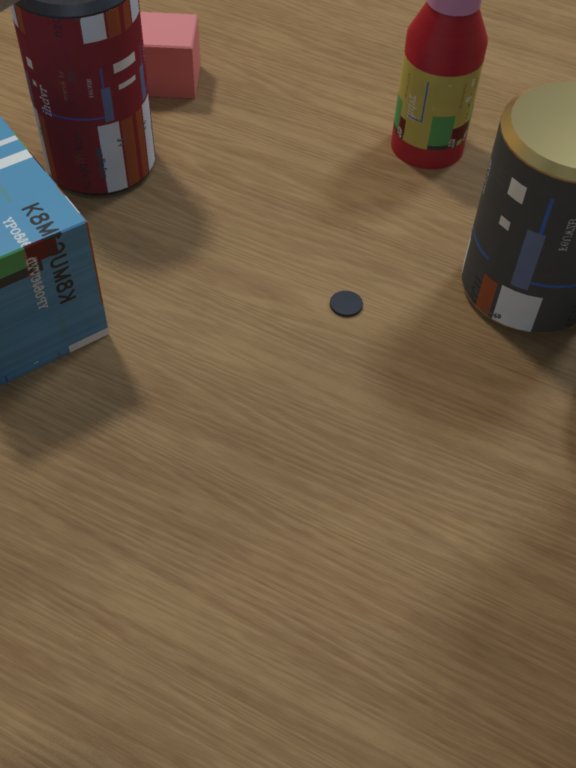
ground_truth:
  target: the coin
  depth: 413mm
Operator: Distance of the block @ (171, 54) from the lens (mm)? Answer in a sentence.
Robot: The z-distance from the camera to the block @ (171, 54) is 481mm.
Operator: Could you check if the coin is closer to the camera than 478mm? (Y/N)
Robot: Y
